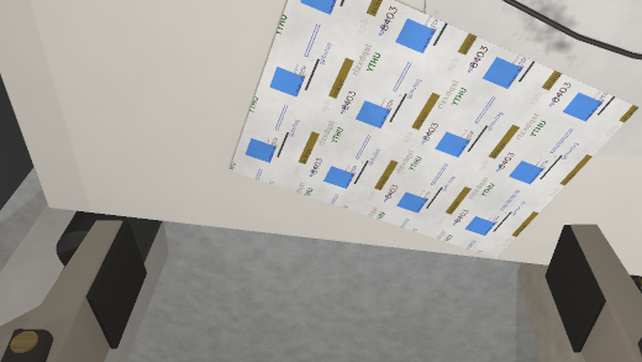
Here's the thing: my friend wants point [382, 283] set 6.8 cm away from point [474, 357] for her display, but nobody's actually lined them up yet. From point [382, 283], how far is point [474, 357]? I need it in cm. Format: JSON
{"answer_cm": 68.6}

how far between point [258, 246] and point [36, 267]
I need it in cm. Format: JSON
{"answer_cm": 75}

